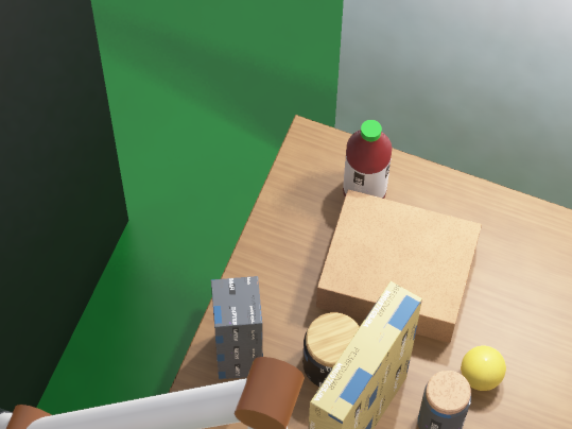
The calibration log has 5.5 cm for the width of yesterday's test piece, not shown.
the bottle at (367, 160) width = 7 cm
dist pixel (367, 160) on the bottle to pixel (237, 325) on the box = 35 cm
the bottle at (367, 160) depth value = 243 cm
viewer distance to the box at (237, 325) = 225 cm
